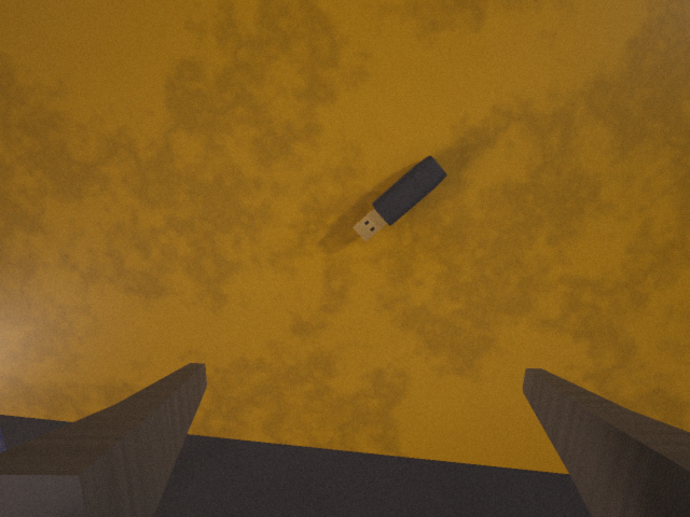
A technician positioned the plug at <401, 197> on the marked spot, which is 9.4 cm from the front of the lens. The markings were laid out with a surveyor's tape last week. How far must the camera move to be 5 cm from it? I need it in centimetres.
4.4 cm
